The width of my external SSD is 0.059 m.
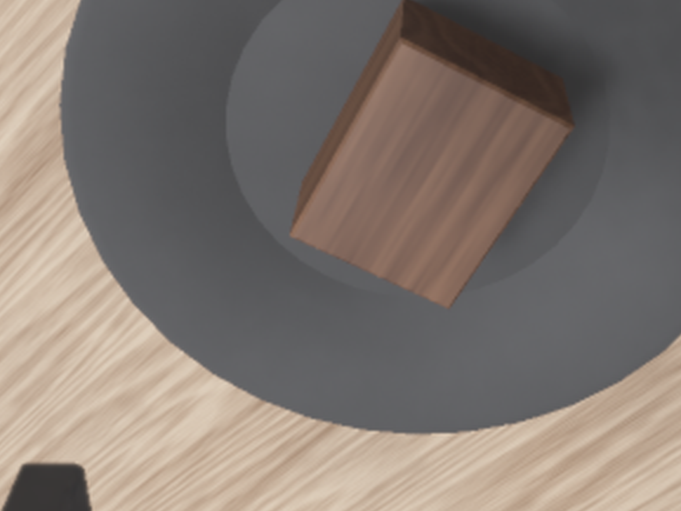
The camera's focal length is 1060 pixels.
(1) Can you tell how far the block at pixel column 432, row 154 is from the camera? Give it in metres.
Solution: 0.222 metres
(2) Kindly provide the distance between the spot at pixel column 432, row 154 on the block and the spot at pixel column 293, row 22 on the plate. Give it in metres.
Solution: 0.046 metres
